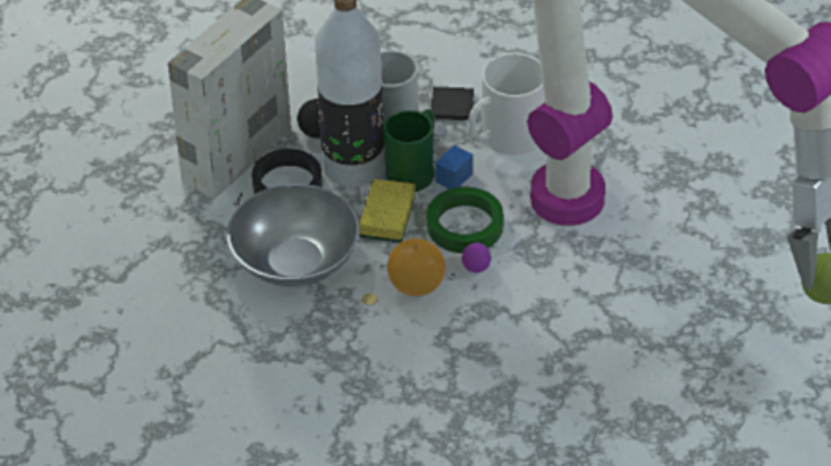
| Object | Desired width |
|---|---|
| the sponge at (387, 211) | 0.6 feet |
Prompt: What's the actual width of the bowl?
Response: 0.6 feet.

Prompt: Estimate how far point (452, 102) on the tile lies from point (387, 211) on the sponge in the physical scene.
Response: 0.8 feet.

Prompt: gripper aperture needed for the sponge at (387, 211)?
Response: 0.2 feet.

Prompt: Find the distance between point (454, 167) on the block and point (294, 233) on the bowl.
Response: 0.8 feet.

